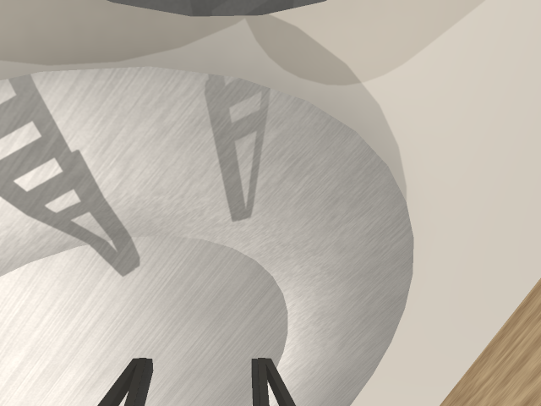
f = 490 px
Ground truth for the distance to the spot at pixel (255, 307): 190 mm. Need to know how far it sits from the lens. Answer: 190 mm
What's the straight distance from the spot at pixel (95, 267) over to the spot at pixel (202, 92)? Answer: 63 mm
